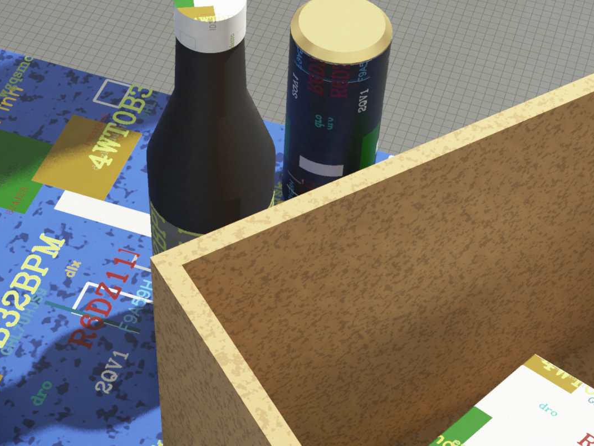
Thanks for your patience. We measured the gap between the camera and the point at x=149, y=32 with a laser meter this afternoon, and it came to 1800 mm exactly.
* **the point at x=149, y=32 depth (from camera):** 1800 mm
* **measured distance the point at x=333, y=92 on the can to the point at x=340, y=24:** 35 mm
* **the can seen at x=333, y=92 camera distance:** 670 mm
